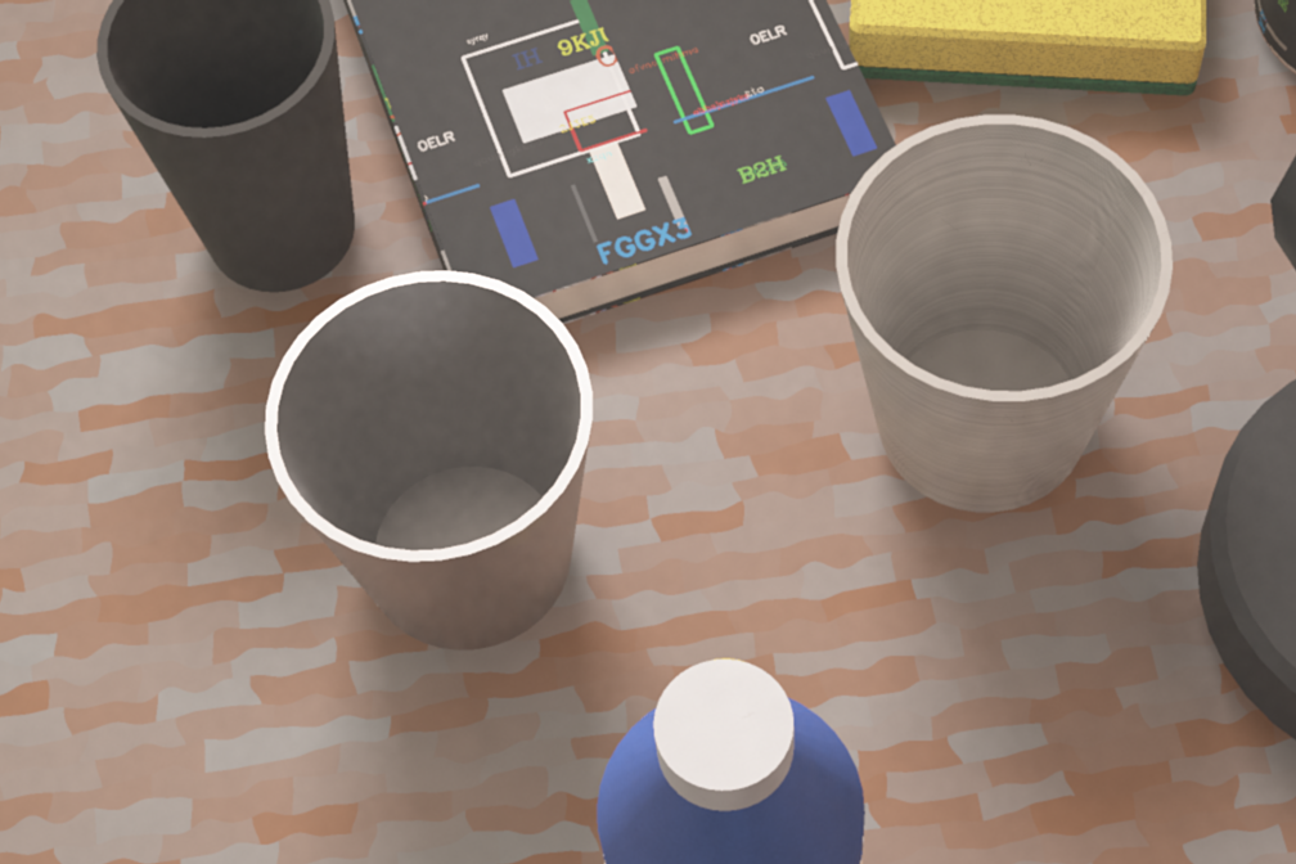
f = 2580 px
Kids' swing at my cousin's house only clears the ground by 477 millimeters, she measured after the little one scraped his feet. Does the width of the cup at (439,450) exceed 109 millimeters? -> no
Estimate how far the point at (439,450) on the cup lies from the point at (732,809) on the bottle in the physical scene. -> 248 millimeters
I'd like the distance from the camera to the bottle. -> 557 millimeters
